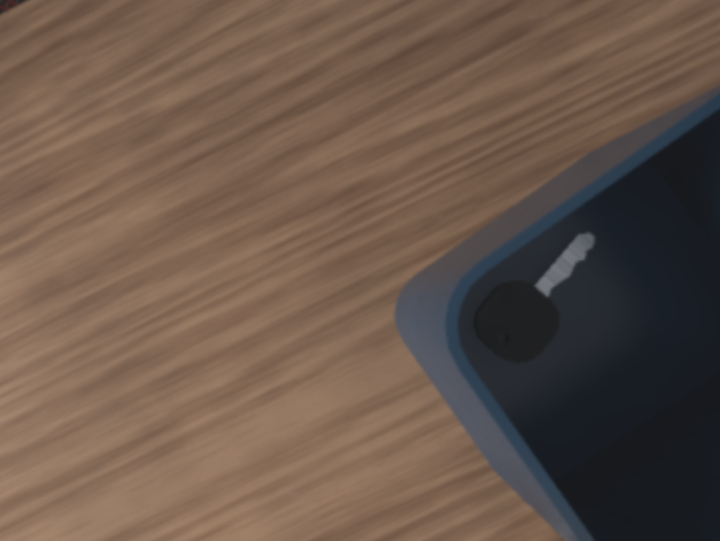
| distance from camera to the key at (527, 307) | 226 mm |
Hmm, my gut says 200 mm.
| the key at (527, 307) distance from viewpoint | 226 mm |
